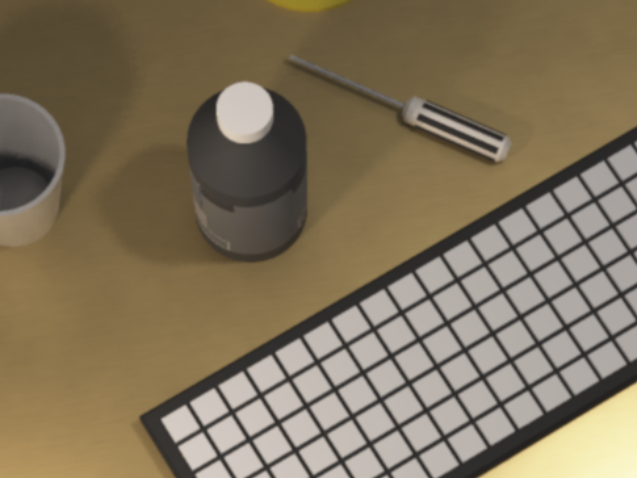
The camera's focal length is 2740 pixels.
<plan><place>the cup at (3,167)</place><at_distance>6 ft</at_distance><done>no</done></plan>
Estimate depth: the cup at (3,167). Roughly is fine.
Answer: 5 ft.
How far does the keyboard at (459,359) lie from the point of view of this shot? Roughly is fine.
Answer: 5 ft.
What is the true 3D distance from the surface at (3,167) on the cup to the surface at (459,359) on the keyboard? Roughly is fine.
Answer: 1 ft.
